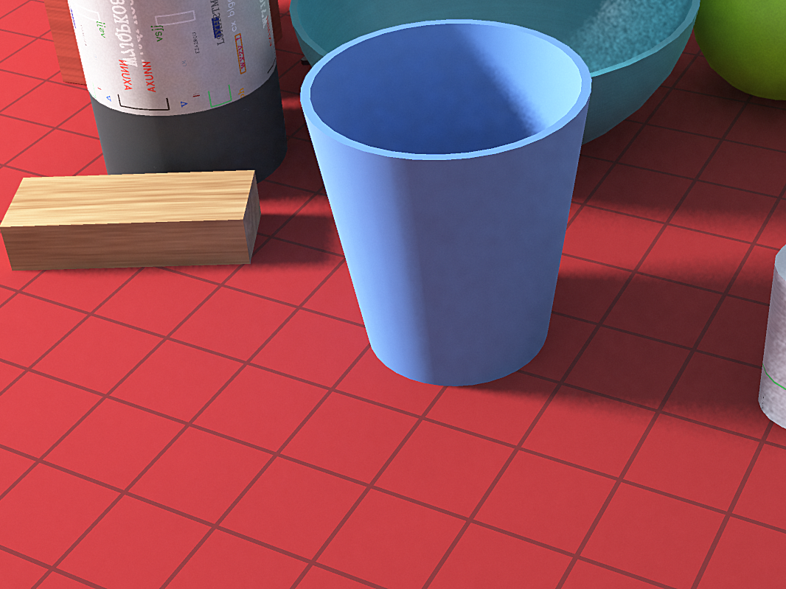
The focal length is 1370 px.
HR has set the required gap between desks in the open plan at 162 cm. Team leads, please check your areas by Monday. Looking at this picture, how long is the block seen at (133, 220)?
9.5 cm.
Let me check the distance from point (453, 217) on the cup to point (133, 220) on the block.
15.6 cm.
